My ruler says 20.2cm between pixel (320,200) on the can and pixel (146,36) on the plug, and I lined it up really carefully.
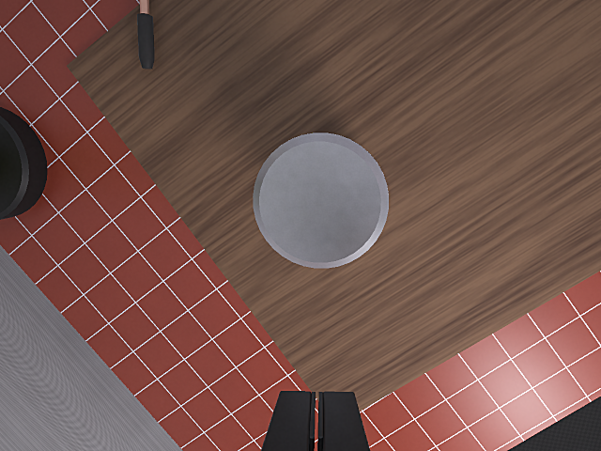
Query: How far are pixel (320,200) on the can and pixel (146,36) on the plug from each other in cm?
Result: 20.2 centimeters
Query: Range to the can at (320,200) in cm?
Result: about 19.4 centimeters
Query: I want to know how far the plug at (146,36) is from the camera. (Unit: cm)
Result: about 30.1 centimeters
